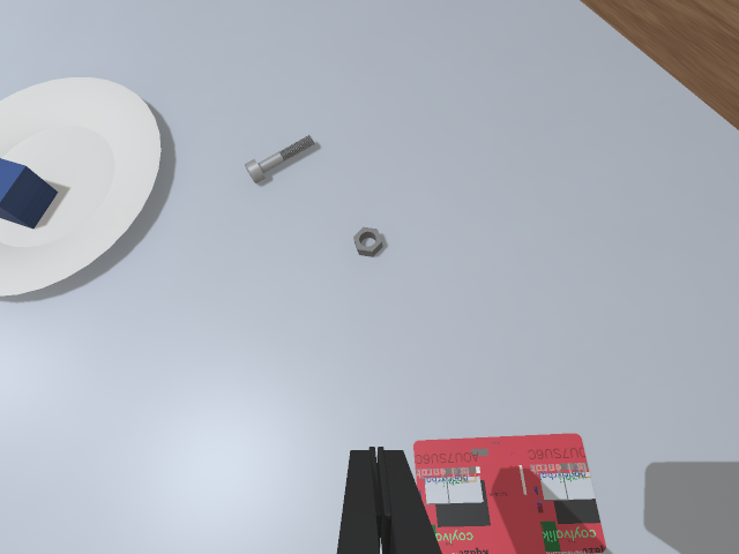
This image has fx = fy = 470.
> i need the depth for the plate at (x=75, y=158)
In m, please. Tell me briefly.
It's roughly 0.347 m from the lens.
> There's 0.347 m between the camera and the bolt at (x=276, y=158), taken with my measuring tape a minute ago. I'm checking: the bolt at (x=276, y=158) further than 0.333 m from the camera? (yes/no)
yes
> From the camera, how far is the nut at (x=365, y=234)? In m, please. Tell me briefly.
That's 0.324 m.
